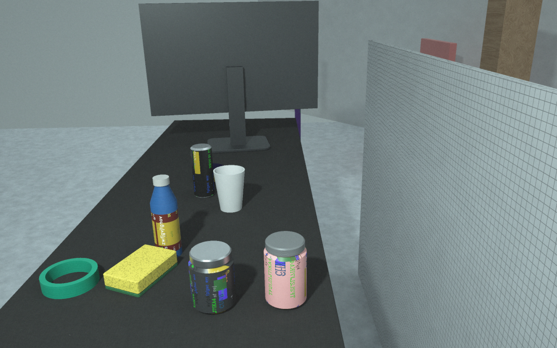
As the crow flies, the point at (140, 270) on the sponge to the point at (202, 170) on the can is 15.7 inches.
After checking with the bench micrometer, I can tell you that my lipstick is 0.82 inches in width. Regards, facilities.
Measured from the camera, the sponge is 30.8 inches away.
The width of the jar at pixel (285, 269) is 2.6 inches.
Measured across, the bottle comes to 1.9 inches.
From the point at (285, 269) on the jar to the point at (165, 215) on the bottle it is 11 inches.
